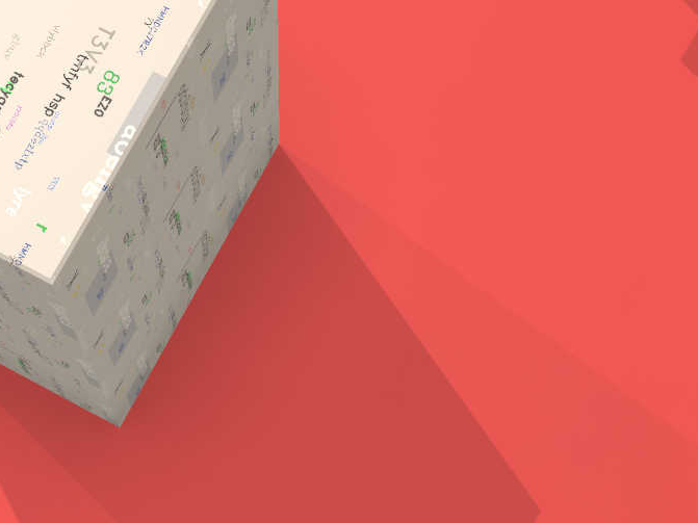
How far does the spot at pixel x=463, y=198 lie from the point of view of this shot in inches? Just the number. 21.3
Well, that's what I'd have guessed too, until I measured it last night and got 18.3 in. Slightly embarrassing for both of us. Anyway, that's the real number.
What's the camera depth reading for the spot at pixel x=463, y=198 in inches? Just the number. 18.3
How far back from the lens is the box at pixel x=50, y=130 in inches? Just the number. 12.8
